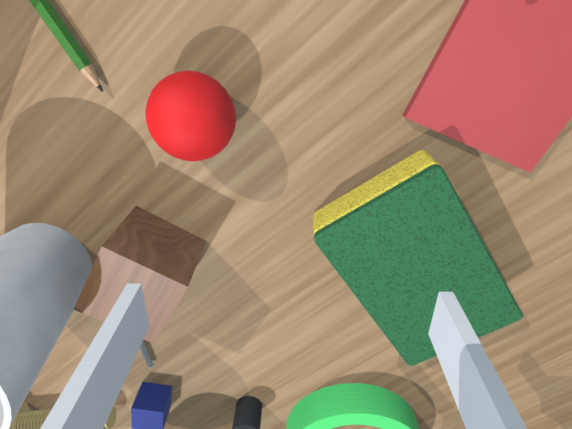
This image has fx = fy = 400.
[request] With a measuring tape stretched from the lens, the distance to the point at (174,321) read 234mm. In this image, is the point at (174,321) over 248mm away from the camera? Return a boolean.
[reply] false
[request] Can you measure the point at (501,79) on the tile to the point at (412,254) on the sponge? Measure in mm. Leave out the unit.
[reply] 82
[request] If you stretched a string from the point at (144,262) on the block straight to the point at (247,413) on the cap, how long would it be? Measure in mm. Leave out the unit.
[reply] 135
